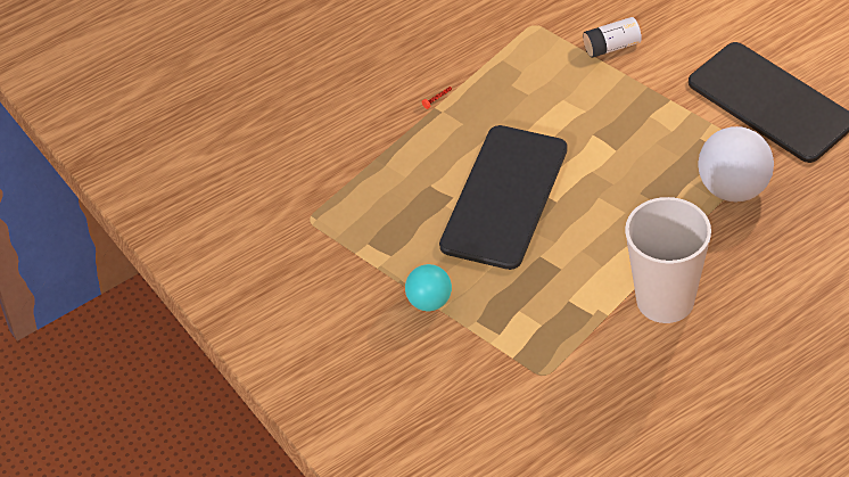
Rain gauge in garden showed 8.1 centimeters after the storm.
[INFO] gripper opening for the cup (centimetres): 6
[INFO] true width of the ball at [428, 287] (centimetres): 4
